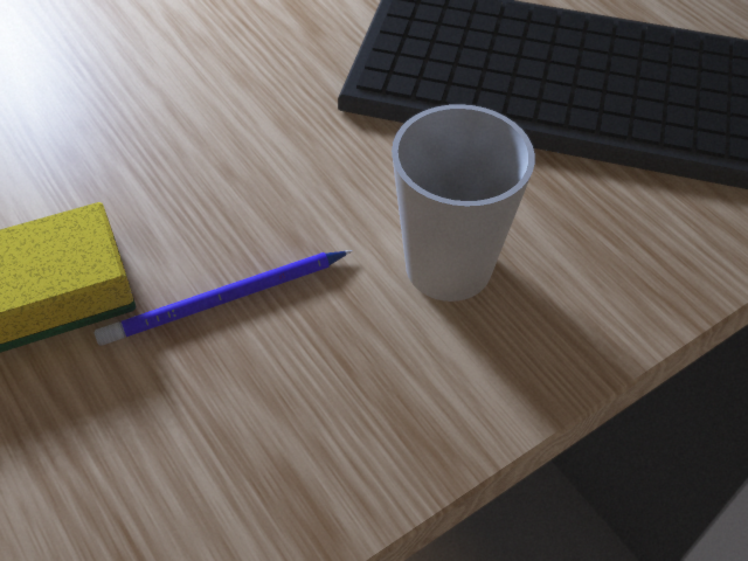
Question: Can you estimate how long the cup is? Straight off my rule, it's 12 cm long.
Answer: 12 cm

